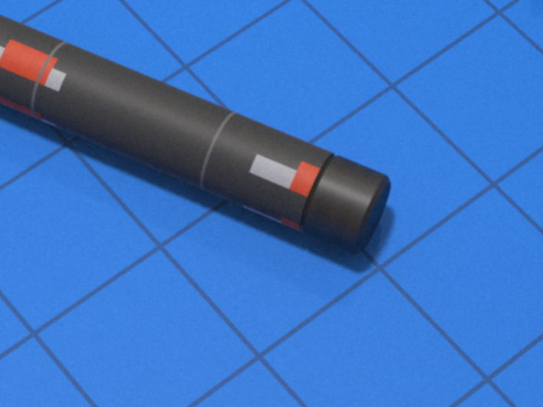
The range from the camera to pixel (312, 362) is 31.7 centimeters.
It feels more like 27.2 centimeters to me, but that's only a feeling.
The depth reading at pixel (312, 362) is 31.7 centimeters.
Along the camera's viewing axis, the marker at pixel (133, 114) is 32.5 centimeters out.
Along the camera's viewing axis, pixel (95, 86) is 32.7 centimeters out.
